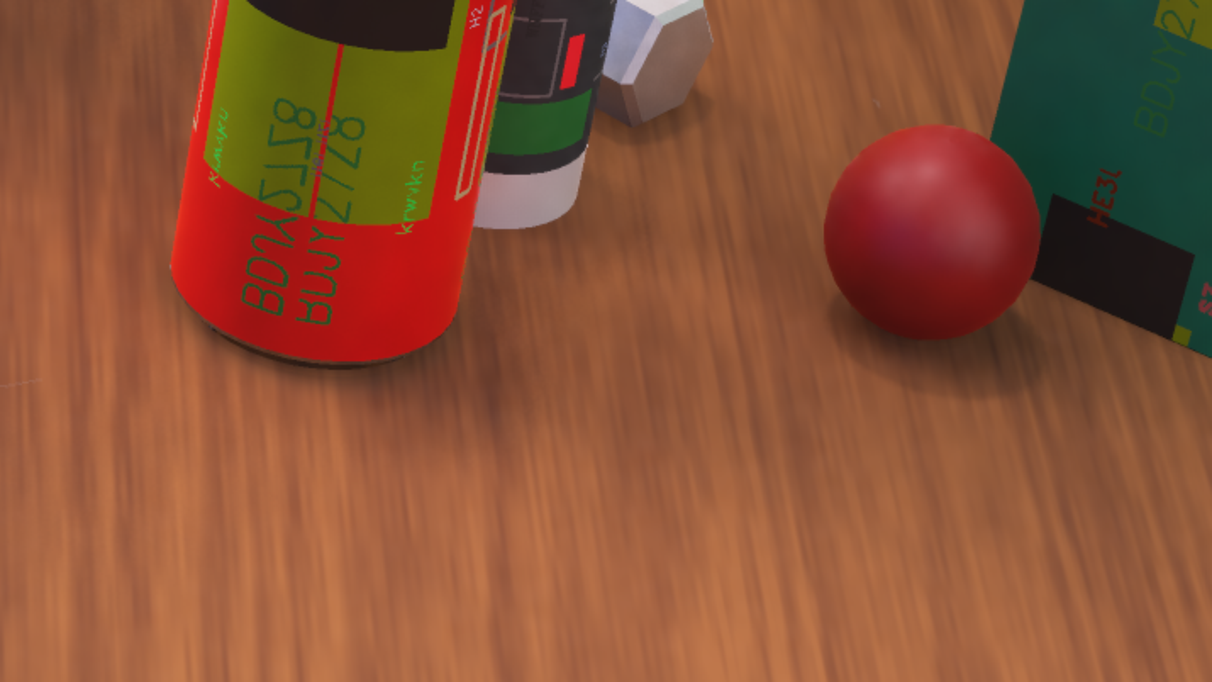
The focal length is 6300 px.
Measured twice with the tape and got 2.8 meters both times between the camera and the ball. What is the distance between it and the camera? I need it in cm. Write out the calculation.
Depth ≈ 280.0 cm (your figure)
There's nothing to calculate: the depth is 280.0 cm.
